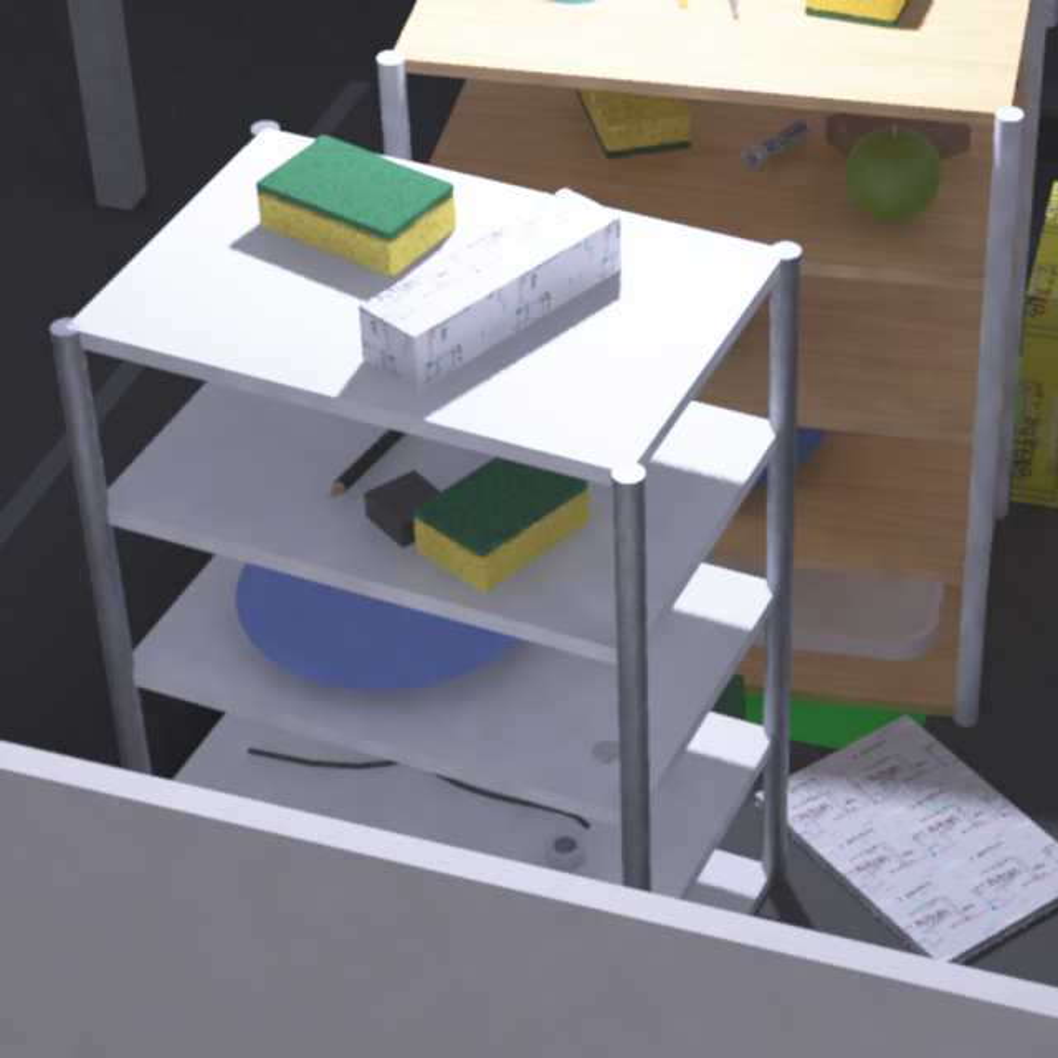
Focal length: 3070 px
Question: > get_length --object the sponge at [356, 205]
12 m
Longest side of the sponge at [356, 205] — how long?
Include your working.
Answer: 12 m can't be right, so I'll go by the picture.
Depth ≈ 196.6 cm
Endpoints: (268, 172), (441, 237)
Size in the image = √((441 − 268)² + (237 − 172)²) = 185 px
Physical size = depth × size in the image / focal length = 196.6 × 185 / 3070 = 11.8 cm
